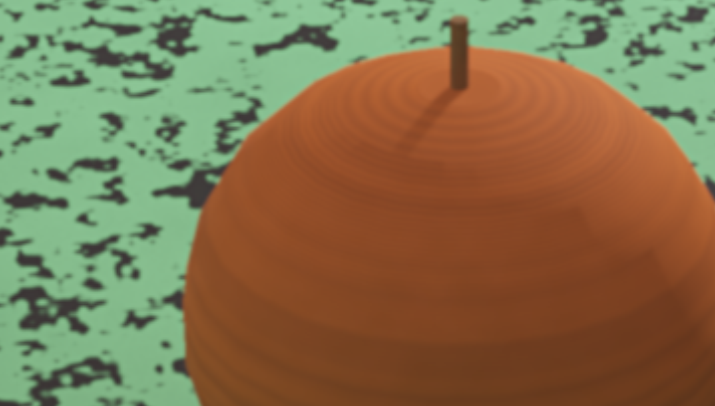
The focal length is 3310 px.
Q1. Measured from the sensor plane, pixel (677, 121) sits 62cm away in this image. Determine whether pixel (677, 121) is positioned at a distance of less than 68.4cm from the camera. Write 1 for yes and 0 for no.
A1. 1

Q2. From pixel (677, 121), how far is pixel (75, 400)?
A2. about 14.1cm

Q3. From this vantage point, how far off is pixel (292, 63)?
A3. about 64.3cm

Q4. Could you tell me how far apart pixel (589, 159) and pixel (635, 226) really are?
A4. about 1.1cm

